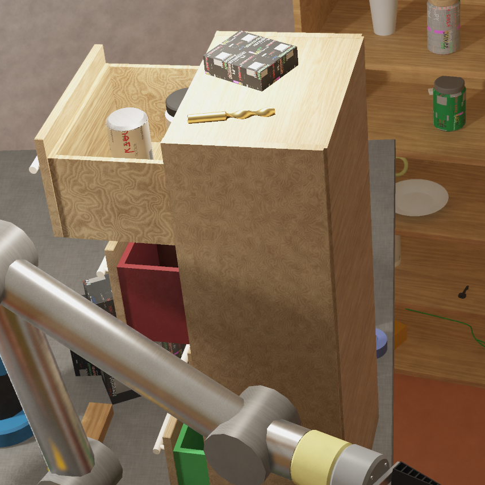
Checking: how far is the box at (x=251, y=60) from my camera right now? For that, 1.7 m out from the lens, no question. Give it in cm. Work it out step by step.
Depth = 170.0 cm (as stated)
So the depth is 170.0 cm.
